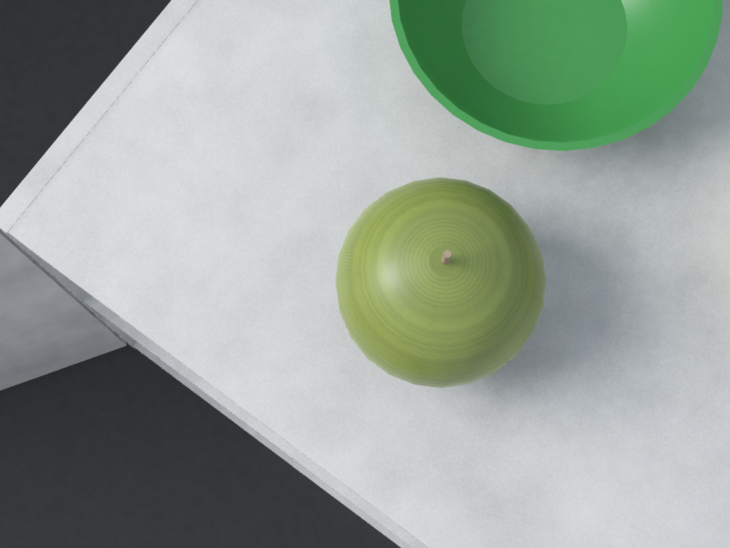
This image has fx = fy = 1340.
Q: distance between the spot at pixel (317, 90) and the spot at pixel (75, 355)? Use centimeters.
around 29.1 centimeters
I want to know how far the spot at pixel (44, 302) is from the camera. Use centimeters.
around 60.5 centimeters
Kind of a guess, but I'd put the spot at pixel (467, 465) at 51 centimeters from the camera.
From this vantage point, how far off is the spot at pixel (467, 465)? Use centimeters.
around 46.9 centimeters
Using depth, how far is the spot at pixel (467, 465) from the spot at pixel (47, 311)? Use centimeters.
around 24.2 centimeters
